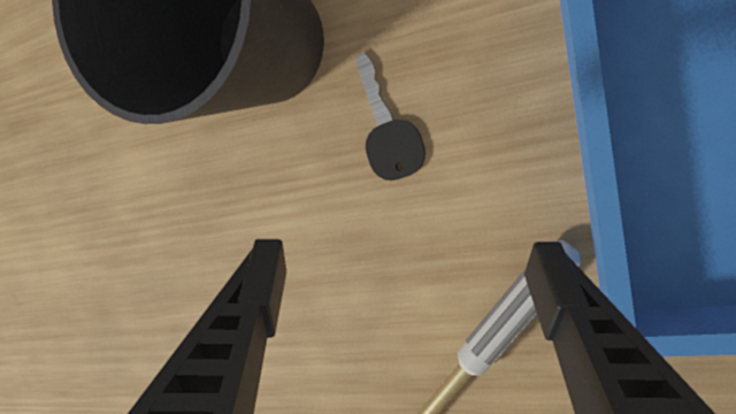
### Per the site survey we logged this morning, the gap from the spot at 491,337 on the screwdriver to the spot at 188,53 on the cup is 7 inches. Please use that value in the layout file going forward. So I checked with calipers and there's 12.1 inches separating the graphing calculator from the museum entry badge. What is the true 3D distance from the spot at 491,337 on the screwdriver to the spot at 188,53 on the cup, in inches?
7 inches

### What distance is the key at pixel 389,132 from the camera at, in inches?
8.2 inches

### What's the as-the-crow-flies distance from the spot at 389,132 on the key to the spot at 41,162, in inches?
8.5 inches

